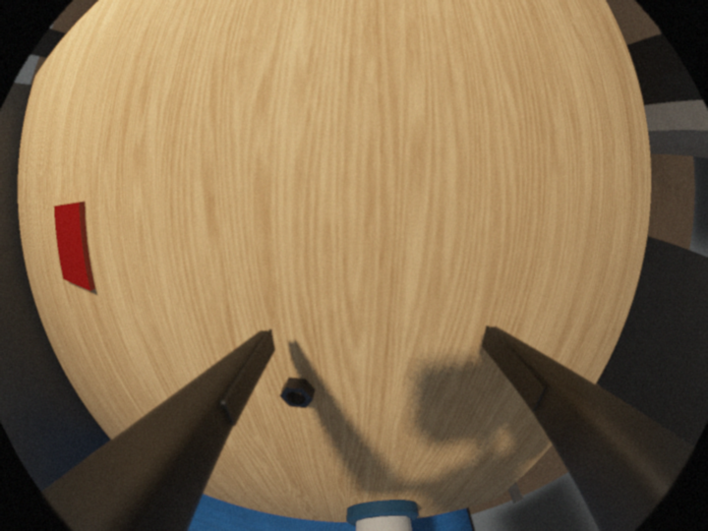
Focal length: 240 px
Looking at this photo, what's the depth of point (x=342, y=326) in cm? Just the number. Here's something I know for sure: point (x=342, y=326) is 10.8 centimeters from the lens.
10.8
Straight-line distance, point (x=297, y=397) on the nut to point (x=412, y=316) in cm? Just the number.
7.8
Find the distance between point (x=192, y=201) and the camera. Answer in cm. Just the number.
9.1
